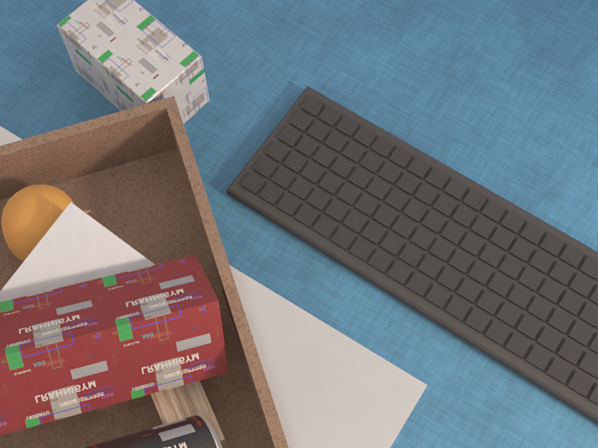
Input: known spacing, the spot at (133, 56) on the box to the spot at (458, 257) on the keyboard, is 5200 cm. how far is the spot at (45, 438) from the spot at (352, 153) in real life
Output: 35.7 cm
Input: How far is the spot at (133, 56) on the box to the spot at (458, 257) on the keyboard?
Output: It looks closer to 33.1 cm, so I'd double-check that 5200 cm.
